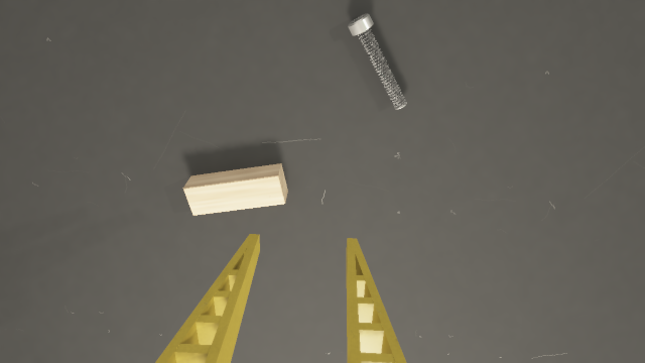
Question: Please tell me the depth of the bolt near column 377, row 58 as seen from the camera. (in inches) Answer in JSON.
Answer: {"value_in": 8.9}

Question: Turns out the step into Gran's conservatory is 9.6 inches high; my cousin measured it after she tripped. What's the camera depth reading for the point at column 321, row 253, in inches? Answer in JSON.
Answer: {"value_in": 11.8}

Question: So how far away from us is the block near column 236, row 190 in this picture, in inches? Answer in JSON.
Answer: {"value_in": 10.1}

